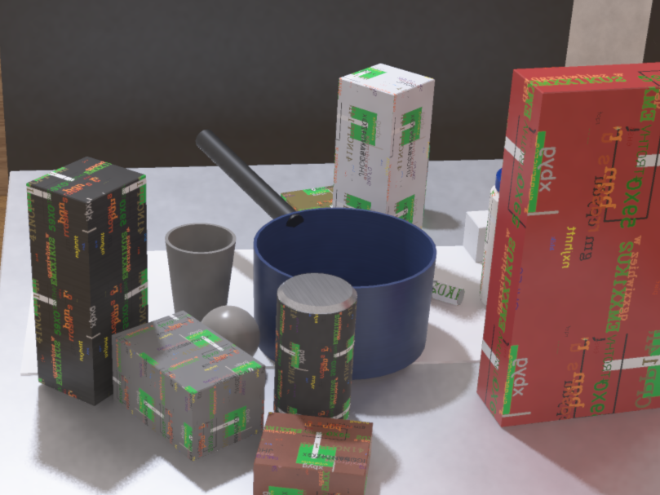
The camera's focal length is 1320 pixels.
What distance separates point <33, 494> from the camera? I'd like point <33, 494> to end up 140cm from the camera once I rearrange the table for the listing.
Along the camera's viewing axis, point <33, 494> is 102cm out.
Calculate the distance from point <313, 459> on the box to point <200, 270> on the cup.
Going straight from point <313, 459> on the box to point <200, 270> on the cup covers 25cm.
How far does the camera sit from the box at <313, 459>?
The camera is separated from the box at <313, 459> by 103cm.
